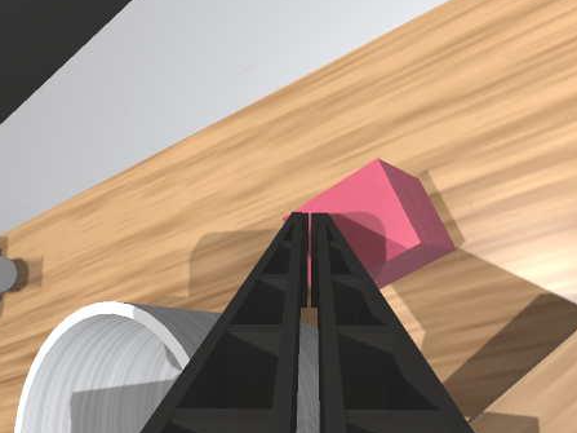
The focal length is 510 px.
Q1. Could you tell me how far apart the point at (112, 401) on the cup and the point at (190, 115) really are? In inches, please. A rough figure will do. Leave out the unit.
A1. 5

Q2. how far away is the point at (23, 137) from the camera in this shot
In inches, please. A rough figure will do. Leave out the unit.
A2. 13

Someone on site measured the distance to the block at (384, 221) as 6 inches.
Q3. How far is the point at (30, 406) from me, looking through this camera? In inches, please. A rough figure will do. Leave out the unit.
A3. 6

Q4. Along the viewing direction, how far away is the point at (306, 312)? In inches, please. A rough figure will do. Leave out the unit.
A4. 8

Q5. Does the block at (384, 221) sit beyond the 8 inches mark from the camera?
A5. No

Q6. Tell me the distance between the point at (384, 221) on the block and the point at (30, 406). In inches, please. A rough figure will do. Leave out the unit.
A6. 5

